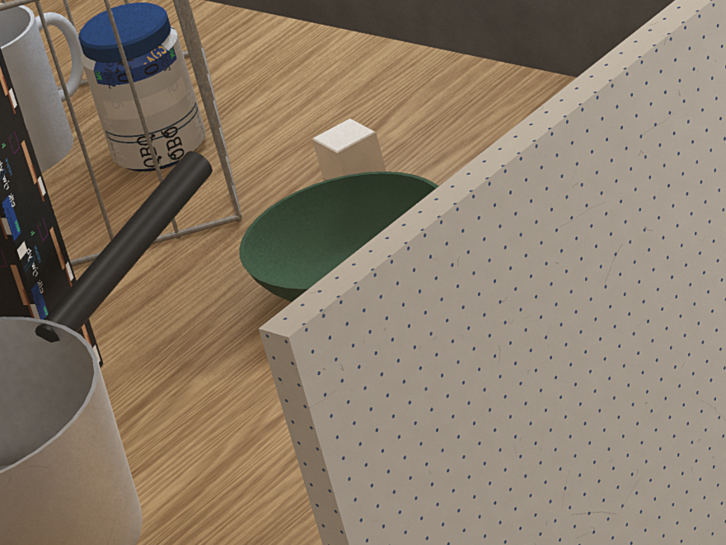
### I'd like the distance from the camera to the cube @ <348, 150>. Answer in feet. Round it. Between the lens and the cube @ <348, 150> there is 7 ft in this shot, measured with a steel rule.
7 ft

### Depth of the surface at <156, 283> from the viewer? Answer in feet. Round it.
7 ft

